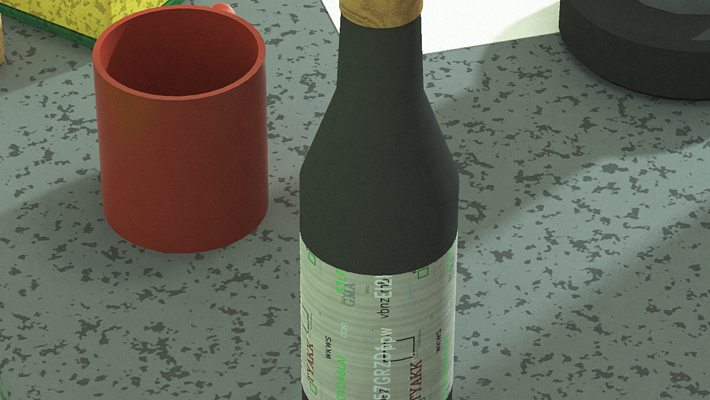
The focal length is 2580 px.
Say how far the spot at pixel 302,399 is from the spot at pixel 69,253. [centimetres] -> around 17.6 cm
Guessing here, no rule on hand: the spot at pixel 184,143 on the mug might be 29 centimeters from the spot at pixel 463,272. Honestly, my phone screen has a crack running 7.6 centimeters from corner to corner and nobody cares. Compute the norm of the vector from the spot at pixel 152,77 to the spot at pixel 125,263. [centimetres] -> around 9.1 cm
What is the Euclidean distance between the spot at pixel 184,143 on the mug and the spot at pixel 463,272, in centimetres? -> around 13.7 cm
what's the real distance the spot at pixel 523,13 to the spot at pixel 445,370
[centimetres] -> around 35.2 cm
